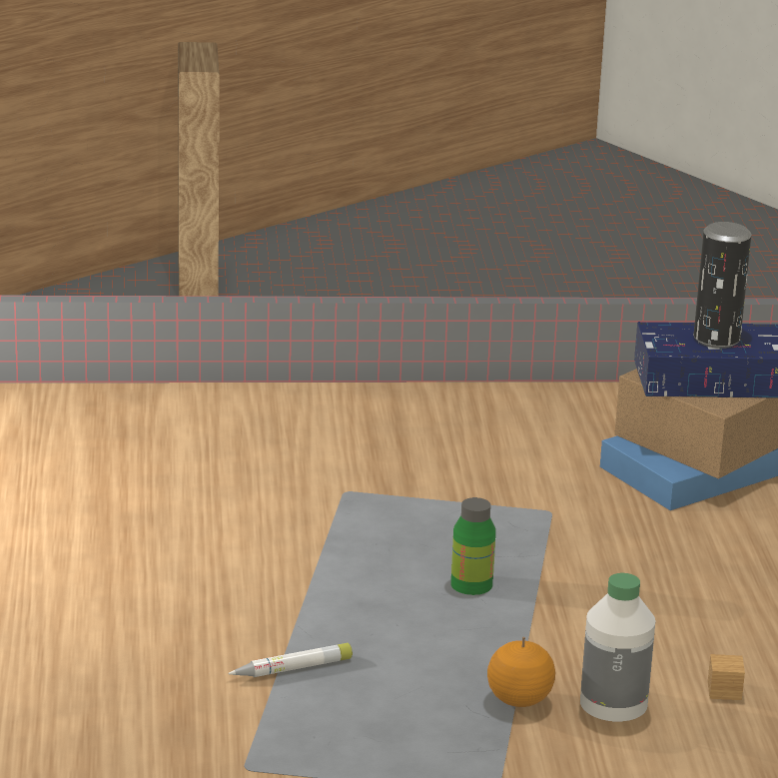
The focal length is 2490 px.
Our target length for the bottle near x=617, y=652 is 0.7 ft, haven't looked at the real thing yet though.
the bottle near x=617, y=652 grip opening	0.2 ft.
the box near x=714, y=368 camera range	9.1 ft.
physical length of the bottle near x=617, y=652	0.5 ft.
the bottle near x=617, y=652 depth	7.7 ft.
